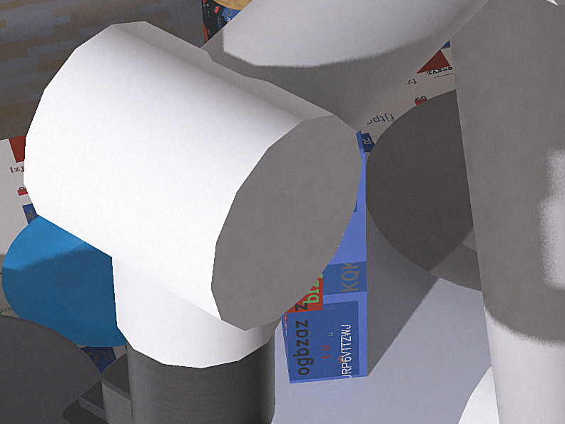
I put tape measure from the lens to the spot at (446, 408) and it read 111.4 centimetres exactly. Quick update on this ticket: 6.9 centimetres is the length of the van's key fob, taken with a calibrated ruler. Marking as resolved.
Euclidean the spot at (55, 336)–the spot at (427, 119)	34.6 centimetres
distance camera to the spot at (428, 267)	117.7 centimetres
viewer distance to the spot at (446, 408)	111.4 centimetres
